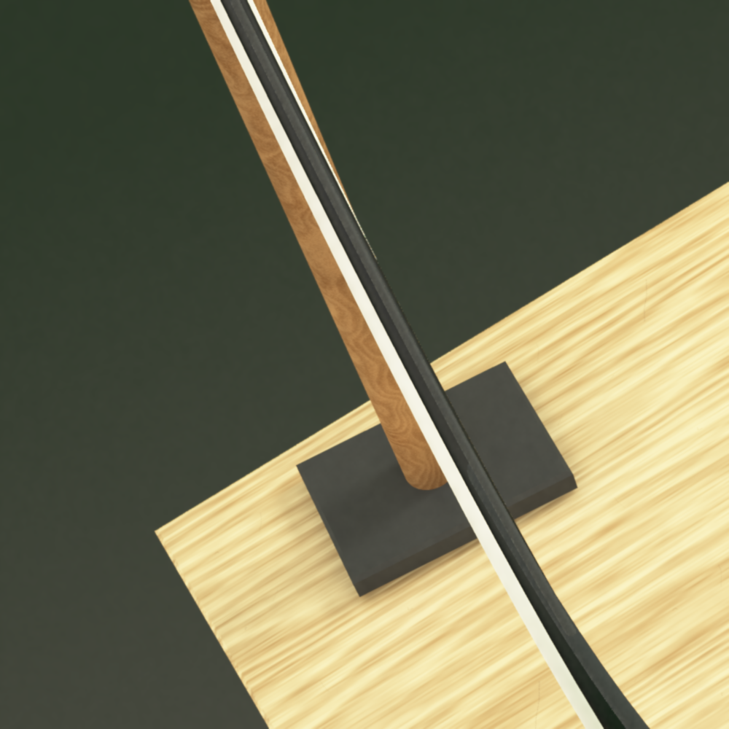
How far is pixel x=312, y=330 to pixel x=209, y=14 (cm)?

137.3 cm

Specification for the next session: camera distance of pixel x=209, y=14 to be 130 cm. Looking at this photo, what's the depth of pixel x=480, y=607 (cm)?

92 cm

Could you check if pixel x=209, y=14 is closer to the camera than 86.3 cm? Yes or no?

yes

